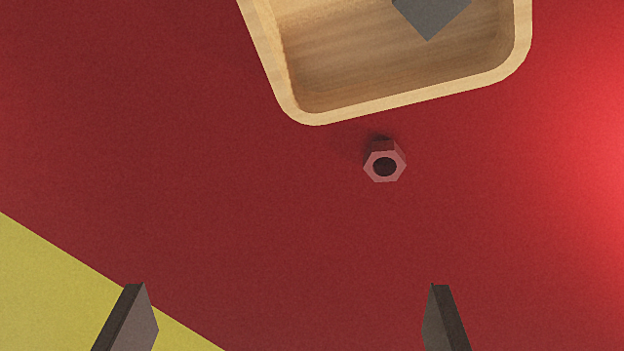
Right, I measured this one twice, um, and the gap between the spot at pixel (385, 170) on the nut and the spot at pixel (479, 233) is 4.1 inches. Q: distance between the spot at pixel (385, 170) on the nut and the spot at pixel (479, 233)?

4.1 inches

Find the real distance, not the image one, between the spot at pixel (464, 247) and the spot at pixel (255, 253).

7.2 inches

